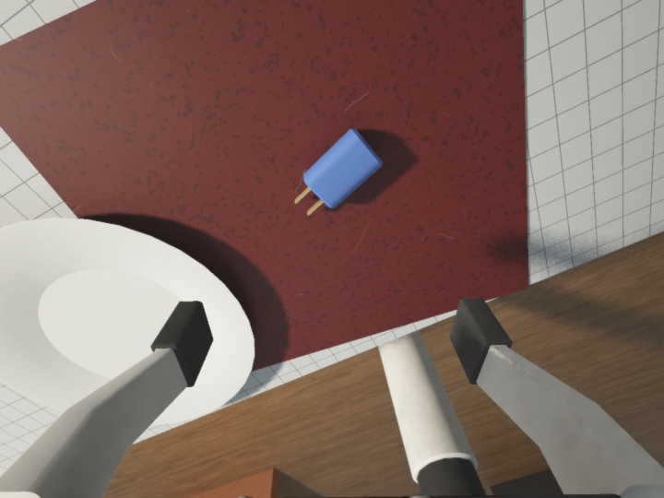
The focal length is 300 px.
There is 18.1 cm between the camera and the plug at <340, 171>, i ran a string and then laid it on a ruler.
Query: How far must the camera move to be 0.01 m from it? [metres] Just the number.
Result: 0.171
